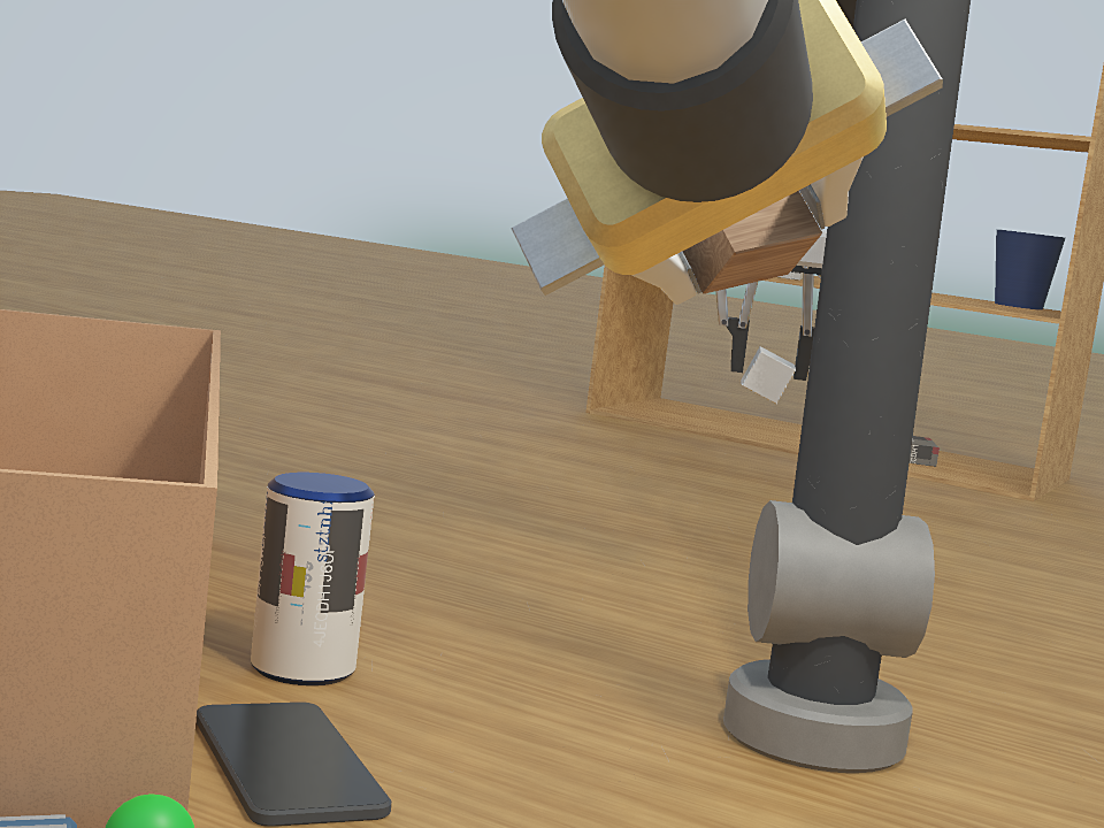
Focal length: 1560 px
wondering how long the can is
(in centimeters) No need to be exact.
I make the can about 13 cm.
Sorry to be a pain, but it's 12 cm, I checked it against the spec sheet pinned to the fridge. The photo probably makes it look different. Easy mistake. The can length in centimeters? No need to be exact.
It's 12 cm long.
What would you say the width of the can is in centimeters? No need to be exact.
6 cm wide.
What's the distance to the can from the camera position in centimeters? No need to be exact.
87 cm from the camera.
